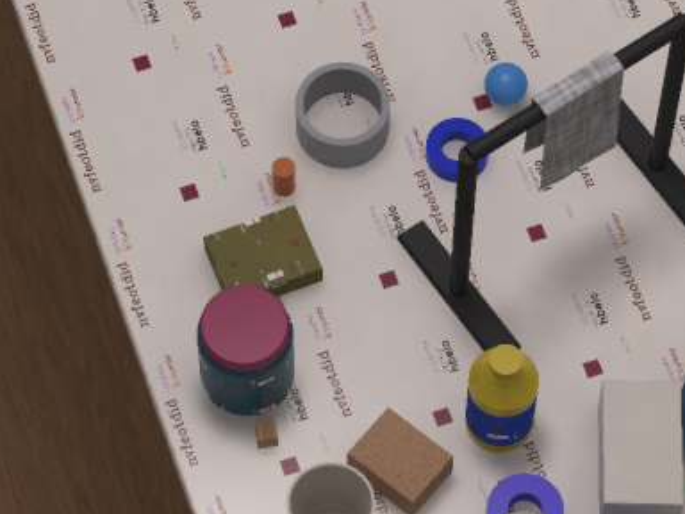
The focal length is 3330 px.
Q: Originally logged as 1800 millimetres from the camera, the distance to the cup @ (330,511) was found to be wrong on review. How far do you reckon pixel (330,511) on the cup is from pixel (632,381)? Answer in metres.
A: 0.3 m.
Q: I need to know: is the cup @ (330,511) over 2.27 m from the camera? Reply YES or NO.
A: YES.
